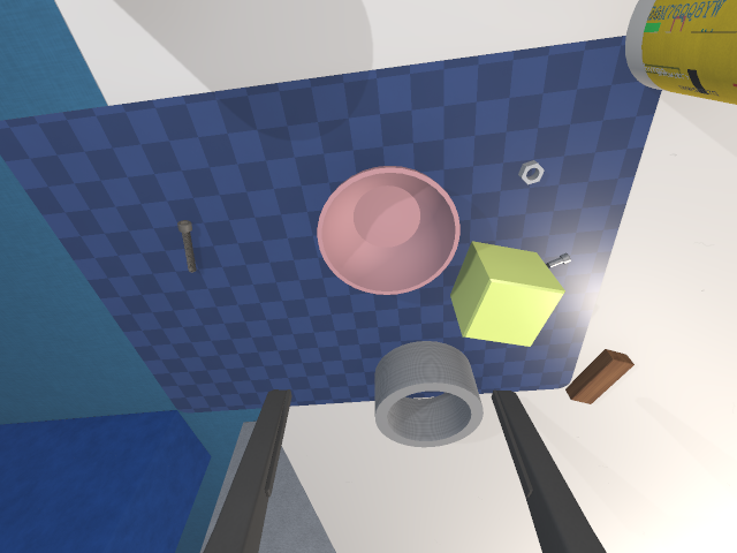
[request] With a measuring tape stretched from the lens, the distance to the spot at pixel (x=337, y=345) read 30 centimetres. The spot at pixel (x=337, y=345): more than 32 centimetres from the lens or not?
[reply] Nope
